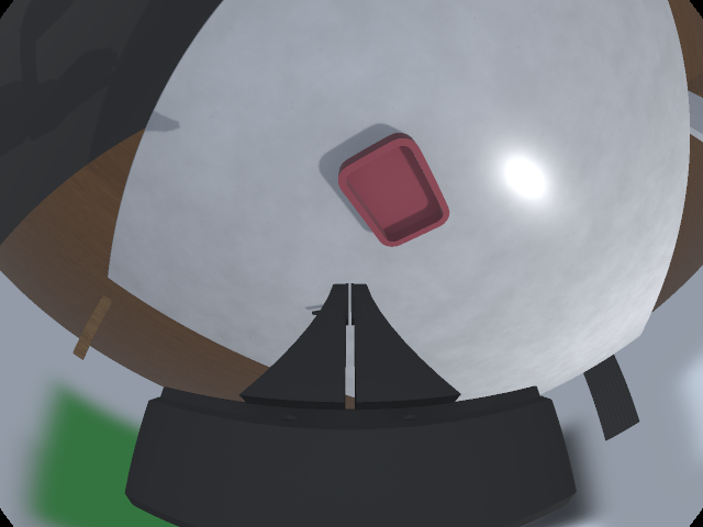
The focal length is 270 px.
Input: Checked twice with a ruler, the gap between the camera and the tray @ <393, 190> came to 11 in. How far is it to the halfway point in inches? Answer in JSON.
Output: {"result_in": 5.5}
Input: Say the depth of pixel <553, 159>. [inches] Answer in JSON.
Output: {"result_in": 9.5}
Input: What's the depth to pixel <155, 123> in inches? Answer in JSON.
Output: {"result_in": 8.3}
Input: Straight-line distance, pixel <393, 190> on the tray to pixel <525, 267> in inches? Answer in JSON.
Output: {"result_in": 10.4}
